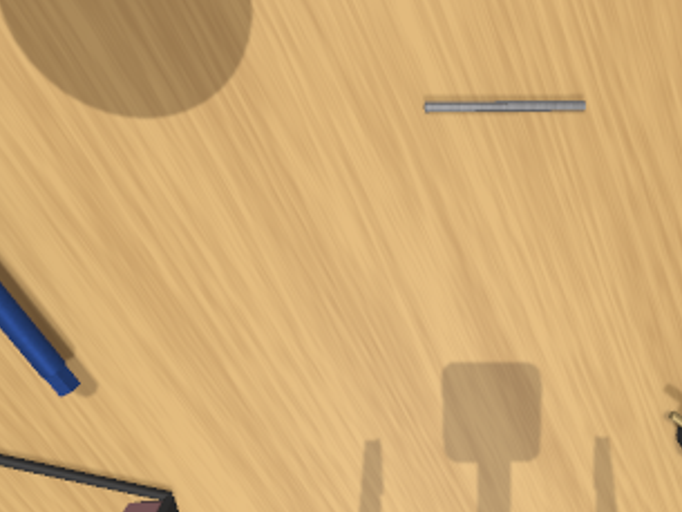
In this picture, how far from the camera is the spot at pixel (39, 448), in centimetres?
33.8 centimeters

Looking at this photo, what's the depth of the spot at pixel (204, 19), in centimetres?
27.4 centimeters

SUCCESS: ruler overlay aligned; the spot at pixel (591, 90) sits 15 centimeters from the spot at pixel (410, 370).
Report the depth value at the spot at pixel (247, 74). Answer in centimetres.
29.7 centimeters

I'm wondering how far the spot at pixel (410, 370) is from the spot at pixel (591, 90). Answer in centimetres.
15 centimeters

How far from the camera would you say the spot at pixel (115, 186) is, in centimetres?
31.4 centimeters

